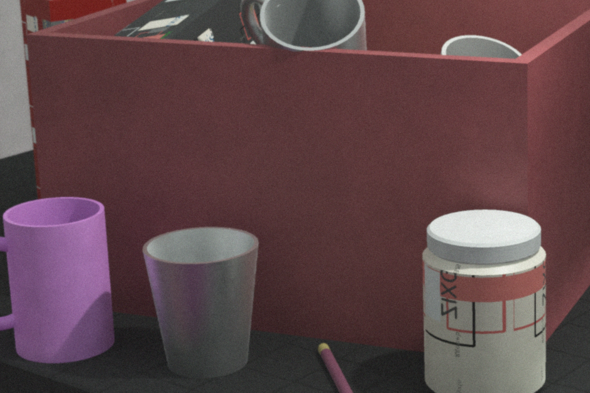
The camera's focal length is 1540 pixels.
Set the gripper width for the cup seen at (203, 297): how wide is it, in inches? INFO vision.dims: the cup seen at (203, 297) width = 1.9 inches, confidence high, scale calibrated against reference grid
1.9 inches
